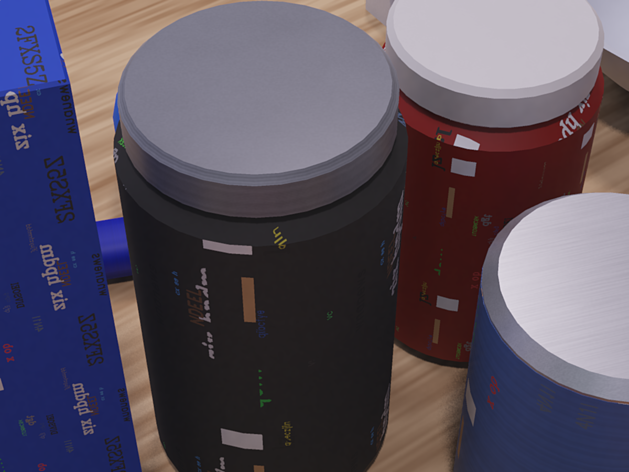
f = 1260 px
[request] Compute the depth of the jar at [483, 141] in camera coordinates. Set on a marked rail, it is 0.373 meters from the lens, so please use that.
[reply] 0.373 meters
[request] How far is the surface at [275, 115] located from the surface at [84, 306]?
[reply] approximately 0.067 meters
